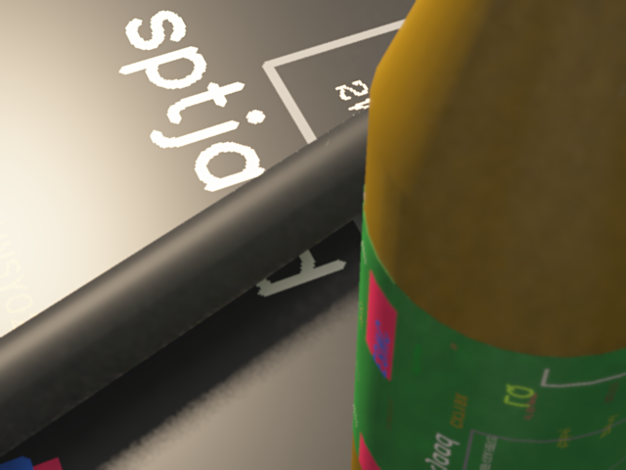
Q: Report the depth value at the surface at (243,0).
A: ~0.41 meters
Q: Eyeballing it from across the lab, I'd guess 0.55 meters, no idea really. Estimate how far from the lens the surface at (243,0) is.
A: ~0.41 meters
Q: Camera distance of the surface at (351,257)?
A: ~0.343 meters
